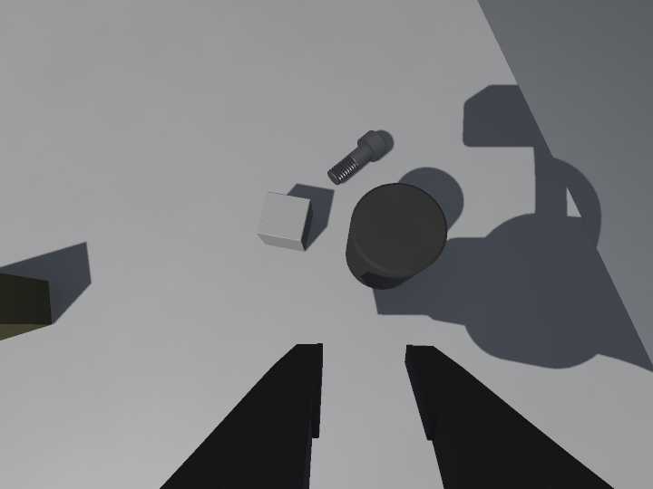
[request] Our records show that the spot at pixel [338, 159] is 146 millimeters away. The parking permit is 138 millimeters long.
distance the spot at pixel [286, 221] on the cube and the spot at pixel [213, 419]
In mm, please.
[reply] 80 millimeters
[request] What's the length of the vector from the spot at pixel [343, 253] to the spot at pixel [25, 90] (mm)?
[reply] 181 millimeters
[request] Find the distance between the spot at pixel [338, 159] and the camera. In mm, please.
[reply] 146 millimeters
